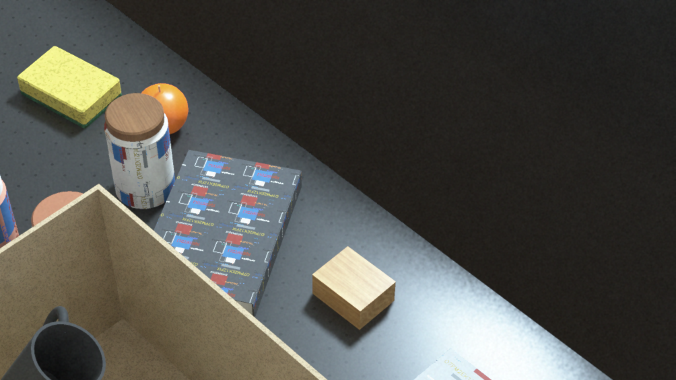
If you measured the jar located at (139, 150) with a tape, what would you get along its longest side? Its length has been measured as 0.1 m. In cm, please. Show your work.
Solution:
Real size ≈ 10.0 cm (as stated)
There's nothing to calculate: the length is 10.0 cm.
